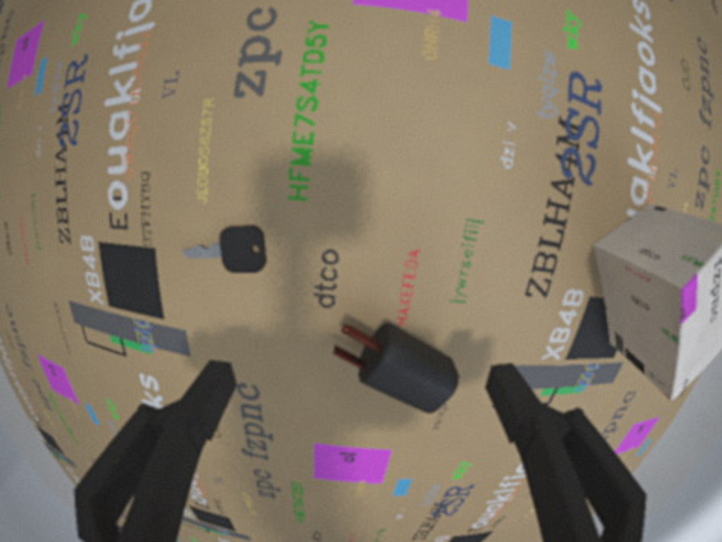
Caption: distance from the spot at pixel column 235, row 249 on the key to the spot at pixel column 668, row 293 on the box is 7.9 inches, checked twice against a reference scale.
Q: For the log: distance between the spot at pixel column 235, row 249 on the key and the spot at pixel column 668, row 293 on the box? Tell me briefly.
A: I'll go with the given 7.9 inches.
